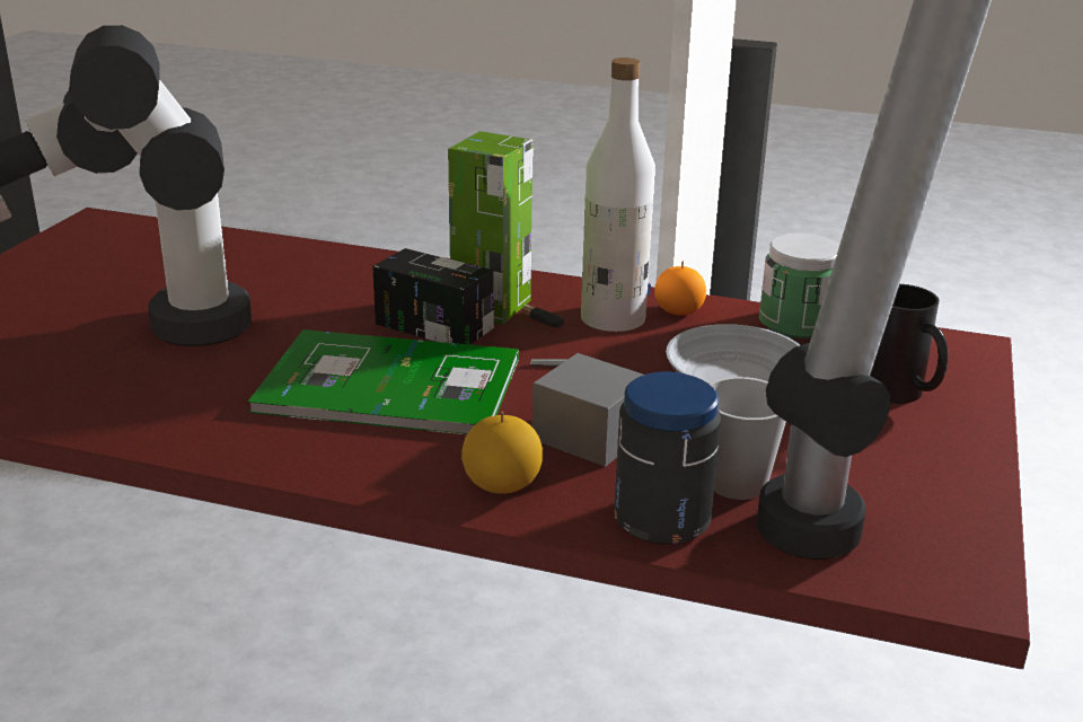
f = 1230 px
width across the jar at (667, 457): 8.1 cm
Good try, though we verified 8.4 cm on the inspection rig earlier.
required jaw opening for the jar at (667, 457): 8.4 cm
